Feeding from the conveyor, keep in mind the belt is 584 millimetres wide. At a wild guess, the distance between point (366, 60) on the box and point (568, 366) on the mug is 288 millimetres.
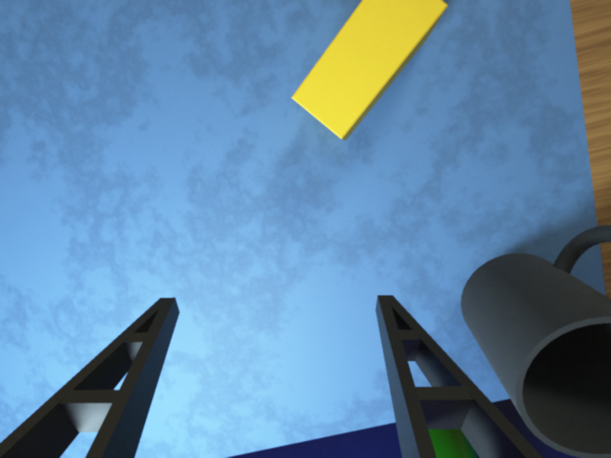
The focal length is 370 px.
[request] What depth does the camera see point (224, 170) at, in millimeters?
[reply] 275 millimetres
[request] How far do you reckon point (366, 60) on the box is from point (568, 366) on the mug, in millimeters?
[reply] 223 millimetres
